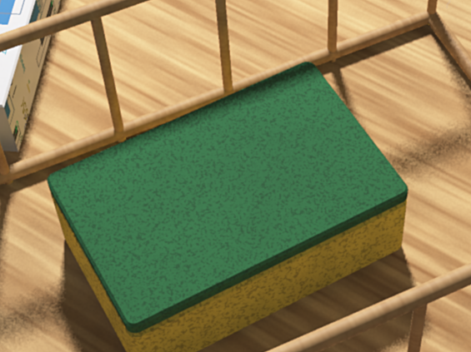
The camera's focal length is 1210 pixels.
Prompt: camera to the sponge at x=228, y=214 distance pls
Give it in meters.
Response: Somewhere near 0.422 meters.

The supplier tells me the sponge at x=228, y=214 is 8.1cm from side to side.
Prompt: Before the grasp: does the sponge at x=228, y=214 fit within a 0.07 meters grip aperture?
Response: No.

